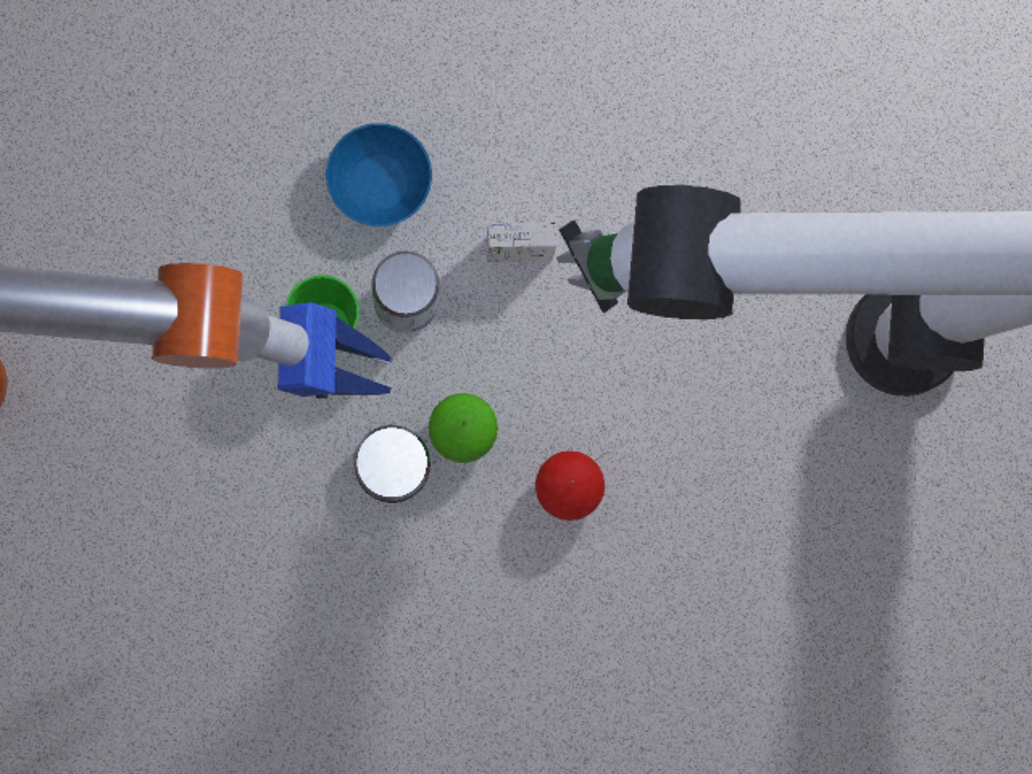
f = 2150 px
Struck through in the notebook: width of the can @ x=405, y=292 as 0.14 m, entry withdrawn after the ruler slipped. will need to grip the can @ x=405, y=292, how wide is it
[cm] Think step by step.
Depth ≈ 234.2 cm
Endpoints: (373, 292), (437, 292)
Apparent span = 437 − 373 = 64 px
True span = depth × apparent span / focal length = 234.2 × 64 / 2150 = 7.0 cm
